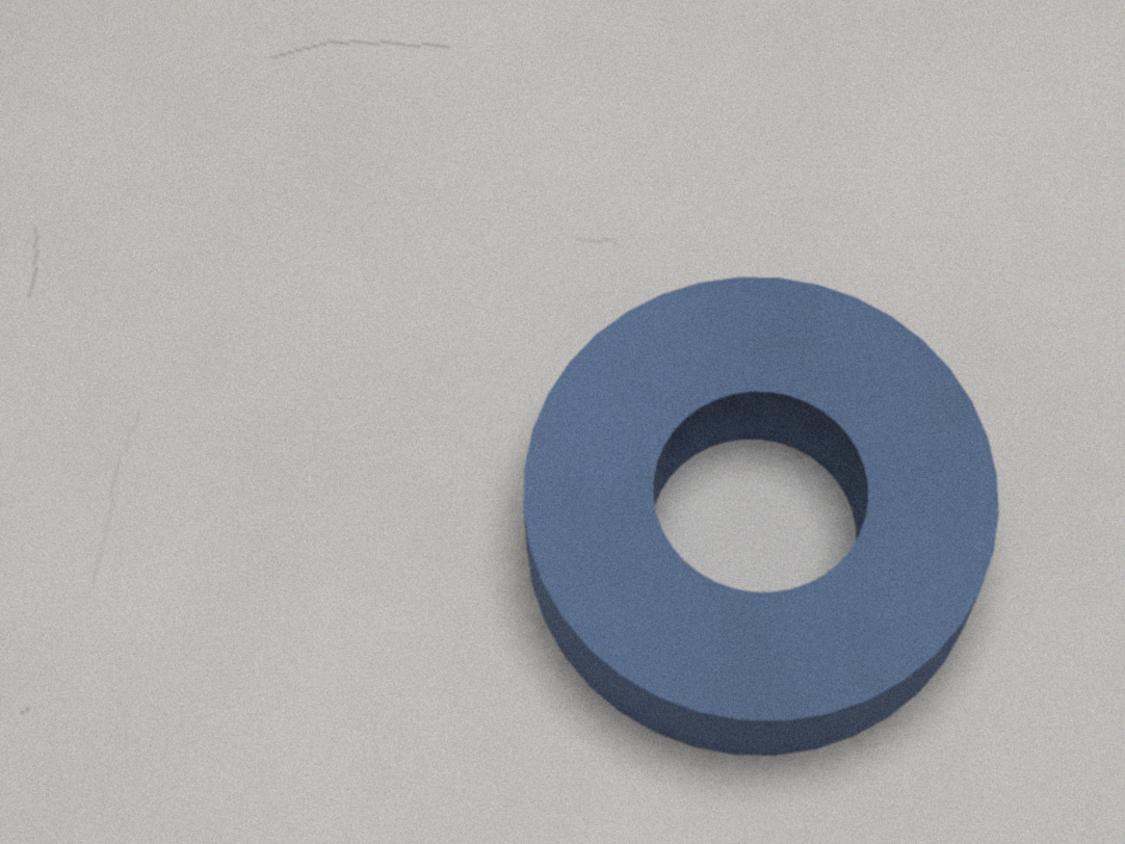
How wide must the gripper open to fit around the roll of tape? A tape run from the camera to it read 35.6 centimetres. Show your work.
Depth = 35.6 cm (as stated)
Edge pixels: (524, 516), (997, 516)
Span in pixels = 997 - 524 = 473 px
Focal length ≈ 2410 px
Real span = depth × span in pixels / focal length = 35.6 × 473 / 2410 = 7.0 cm
